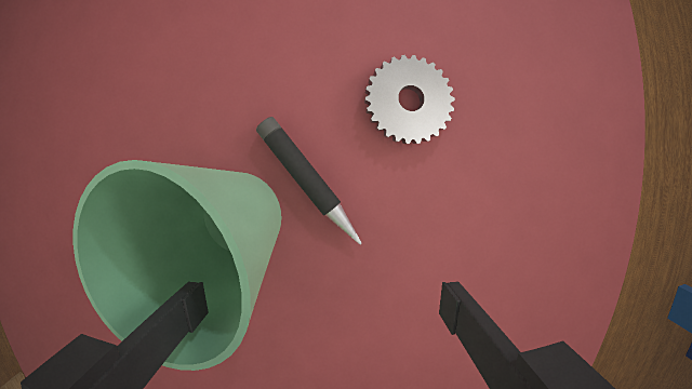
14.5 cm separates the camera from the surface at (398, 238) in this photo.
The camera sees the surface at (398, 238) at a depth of 14.5 cm.
